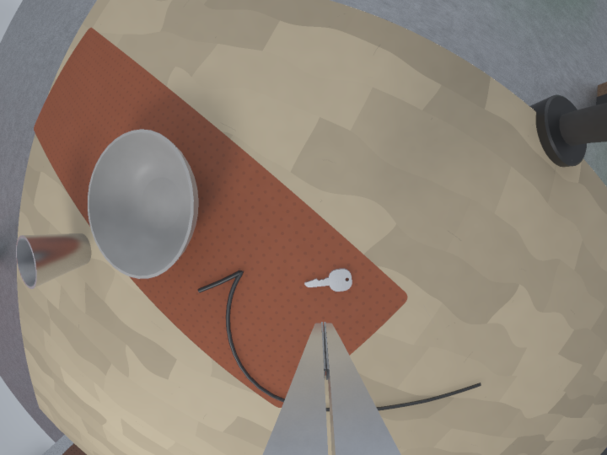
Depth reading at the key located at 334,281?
25.9 cm
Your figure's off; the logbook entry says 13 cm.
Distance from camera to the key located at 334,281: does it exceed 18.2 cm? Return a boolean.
False
